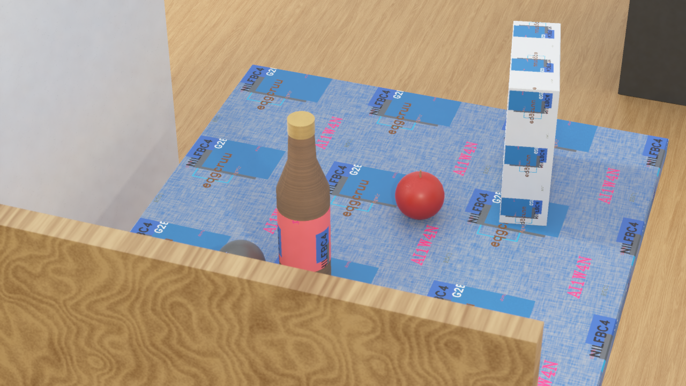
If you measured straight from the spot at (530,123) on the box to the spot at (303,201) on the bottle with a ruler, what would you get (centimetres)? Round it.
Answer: I'd say 30 cm.
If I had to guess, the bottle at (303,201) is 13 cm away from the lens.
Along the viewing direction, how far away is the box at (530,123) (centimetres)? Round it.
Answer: Depth: 169 cm.
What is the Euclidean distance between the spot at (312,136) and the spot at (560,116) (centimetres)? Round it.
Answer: roughly 214 cm
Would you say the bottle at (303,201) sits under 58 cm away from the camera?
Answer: No.
